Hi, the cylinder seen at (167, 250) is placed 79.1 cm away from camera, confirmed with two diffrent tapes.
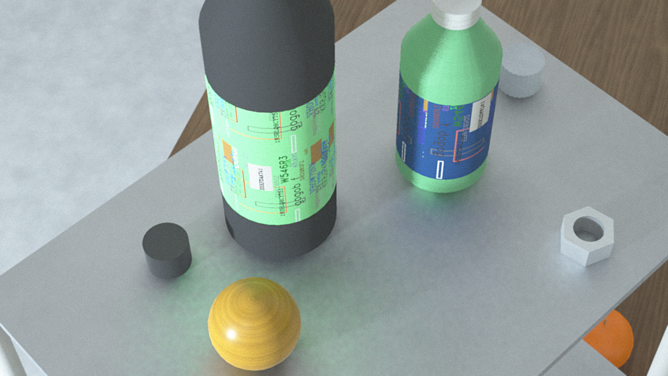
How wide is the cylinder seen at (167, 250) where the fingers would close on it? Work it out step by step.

Depth ≈ 79.1 cm (as stated)
Edges: (144, 255), (189, 246)
Span in the image = √((189 − 144)² + (255 − 246)²) = 46 px
Focal length ≈ 1230 px
Actual span = depth × span in the image ÷ focal length = 79.1 × 46 ÷ 1230 = 3.0 cm
